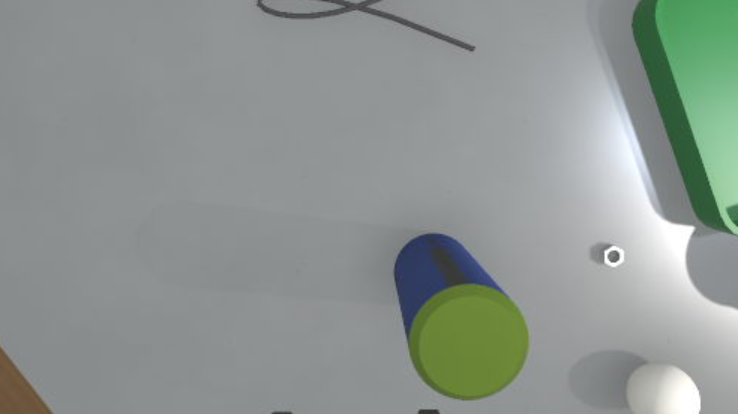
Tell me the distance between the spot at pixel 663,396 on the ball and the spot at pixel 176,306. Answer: roughly 32.2 centimeters
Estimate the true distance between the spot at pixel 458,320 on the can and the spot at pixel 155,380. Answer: roughly 24.6 centimeters
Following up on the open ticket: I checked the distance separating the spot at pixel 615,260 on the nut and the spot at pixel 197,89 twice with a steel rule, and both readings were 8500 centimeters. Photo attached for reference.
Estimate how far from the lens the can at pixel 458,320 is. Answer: roughly 23.4 centimeters
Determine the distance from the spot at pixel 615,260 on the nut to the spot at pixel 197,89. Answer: Roughly 30.2 centimeters. The 8500 centimeters figure must have the wrong number or unit.
